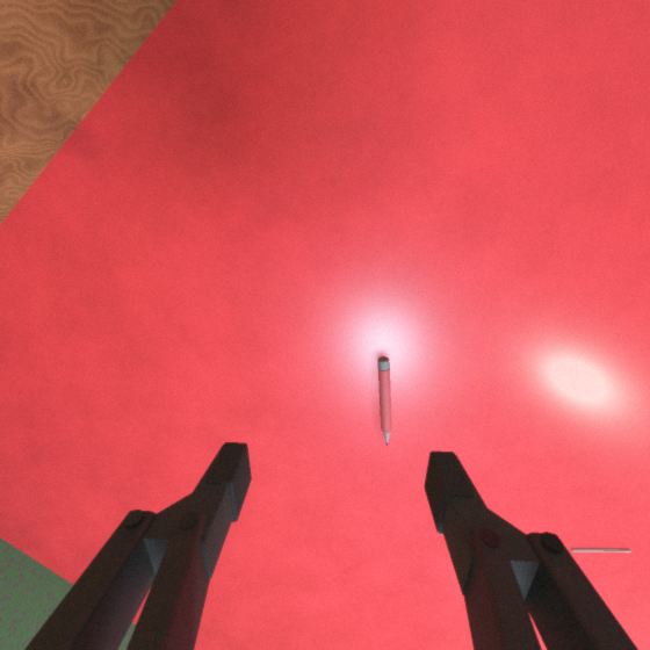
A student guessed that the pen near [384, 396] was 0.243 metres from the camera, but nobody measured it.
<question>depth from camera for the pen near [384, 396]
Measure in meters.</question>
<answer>Roughly 0.278 m.</answer>
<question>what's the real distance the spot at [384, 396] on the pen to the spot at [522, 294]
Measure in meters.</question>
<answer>Roughly 0.146 m.</answer>
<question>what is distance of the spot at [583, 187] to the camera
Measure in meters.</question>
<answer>Roughly 0.219 m.</answer>
